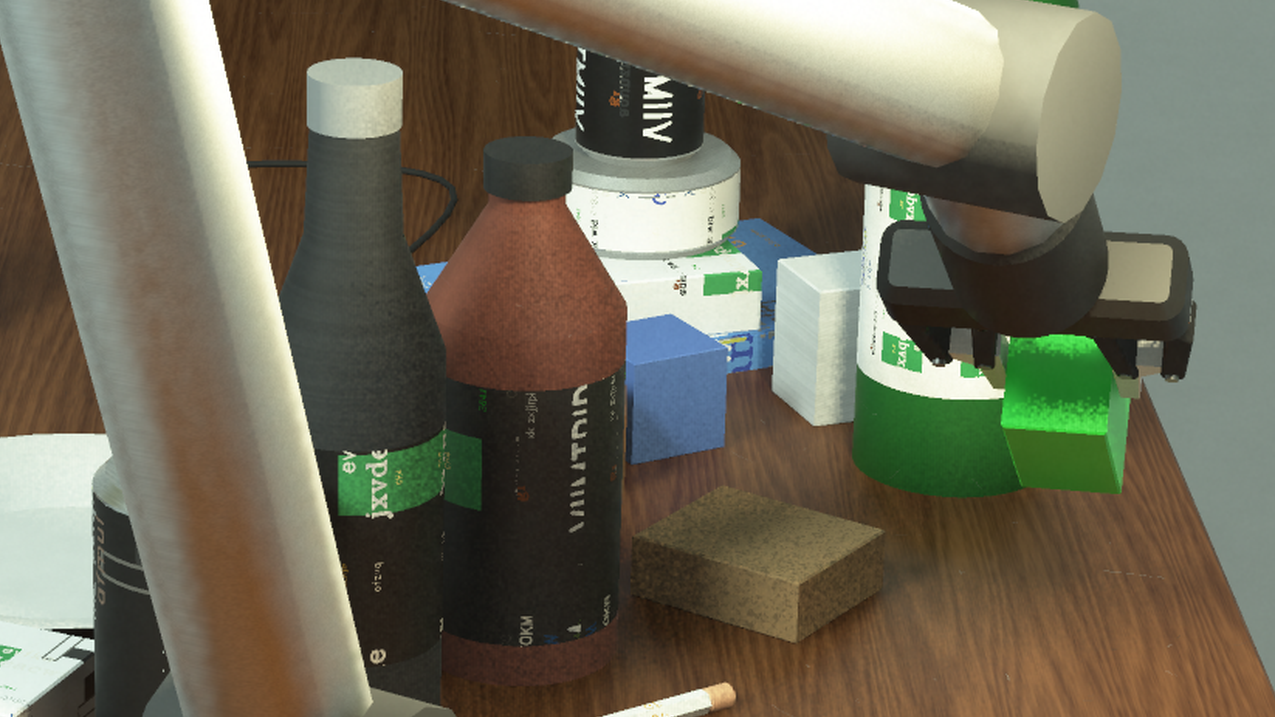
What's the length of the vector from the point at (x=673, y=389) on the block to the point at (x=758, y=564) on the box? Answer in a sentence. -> The straight-line distance between the point at (x=673, y=389) on the block and the point at (x=758, y=564) on the box is 0.16 metres.
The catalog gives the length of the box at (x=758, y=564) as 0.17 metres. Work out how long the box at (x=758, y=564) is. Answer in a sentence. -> The longest visible dimension of the box at (x=758, y=564) is 0.17 metres.
